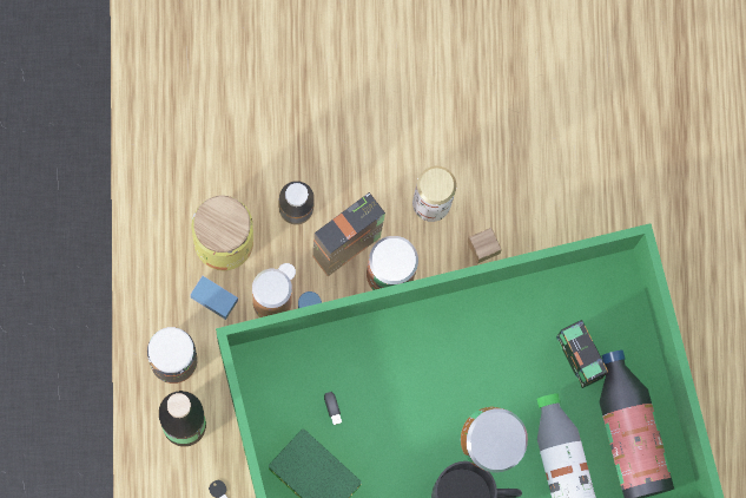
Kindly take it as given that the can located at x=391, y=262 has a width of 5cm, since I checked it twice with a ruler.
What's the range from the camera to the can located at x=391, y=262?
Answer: 280cm
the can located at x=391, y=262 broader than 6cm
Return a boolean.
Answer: false
